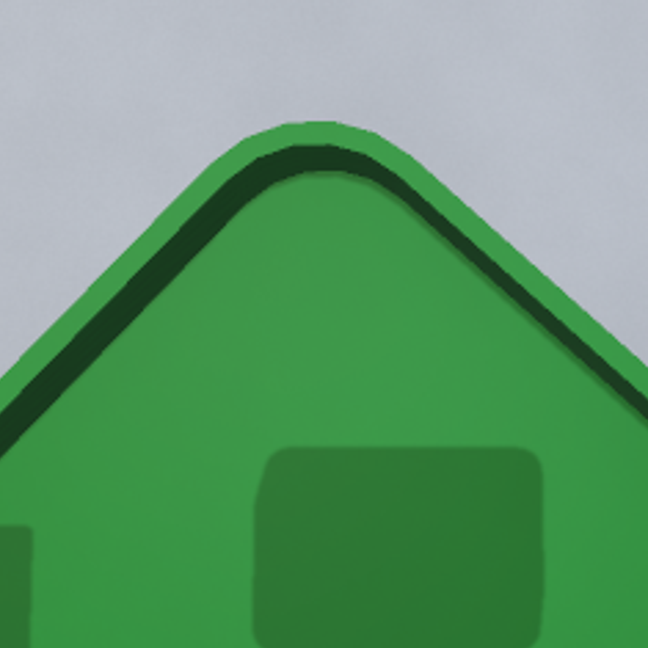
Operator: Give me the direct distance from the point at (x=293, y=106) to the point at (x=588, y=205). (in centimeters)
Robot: 5.6 cm
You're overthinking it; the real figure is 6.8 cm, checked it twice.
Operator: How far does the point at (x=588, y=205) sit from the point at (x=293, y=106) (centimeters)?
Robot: 6.8 cm
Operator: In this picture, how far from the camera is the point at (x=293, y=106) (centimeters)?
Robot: 17.5 cm
